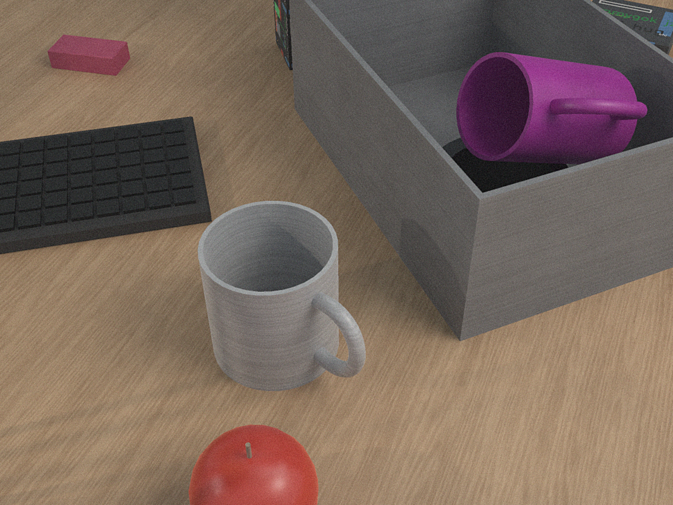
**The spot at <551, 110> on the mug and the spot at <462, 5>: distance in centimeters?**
Looks like 26.2 centimeters.

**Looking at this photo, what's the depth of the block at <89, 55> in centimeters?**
78.7 centimeters, roughly.

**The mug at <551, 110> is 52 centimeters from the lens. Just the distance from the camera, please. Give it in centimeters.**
It's 52 centimeters away.

